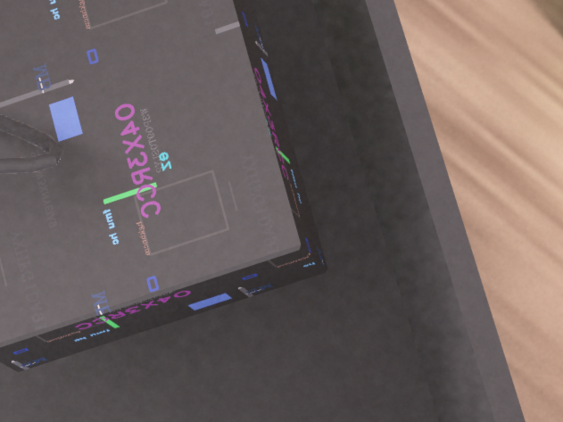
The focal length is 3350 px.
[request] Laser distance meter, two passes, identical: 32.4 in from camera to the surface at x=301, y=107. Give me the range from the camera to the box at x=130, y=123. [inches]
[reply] 28.5
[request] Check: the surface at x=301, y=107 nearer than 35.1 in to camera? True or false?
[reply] true
